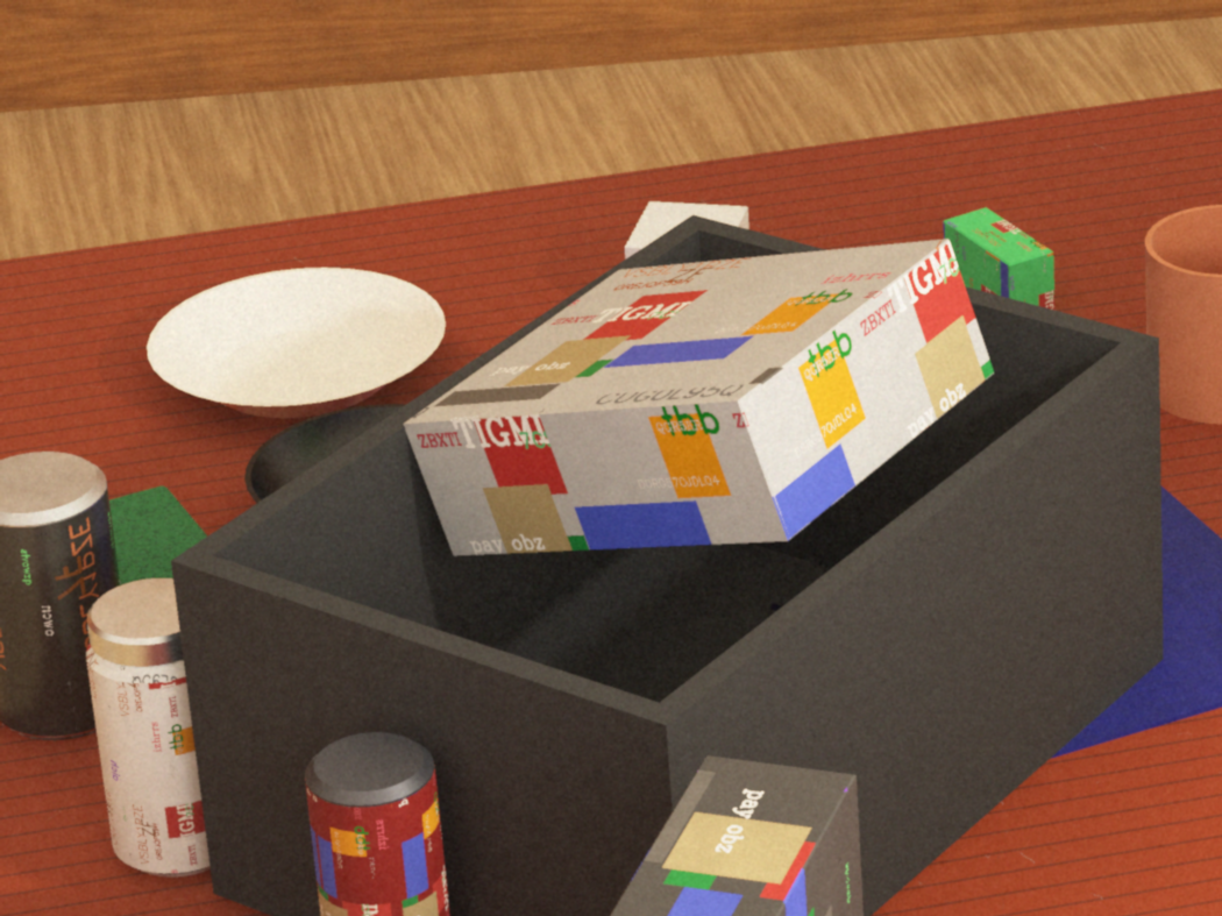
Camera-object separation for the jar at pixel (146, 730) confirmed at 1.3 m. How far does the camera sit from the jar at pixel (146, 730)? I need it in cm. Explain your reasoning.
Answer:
Distance = 130.0 cm (from the question)
Answer: 130.0 cm
